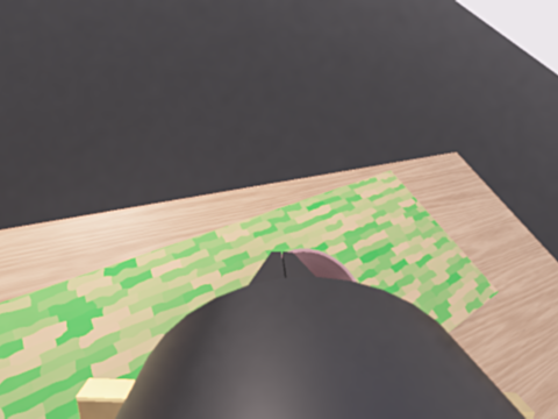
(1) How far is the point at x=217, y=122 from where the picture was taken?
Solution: 60.6 inches
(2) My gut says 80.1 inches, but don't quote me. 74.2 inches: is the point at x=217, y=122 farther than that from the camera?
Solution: no
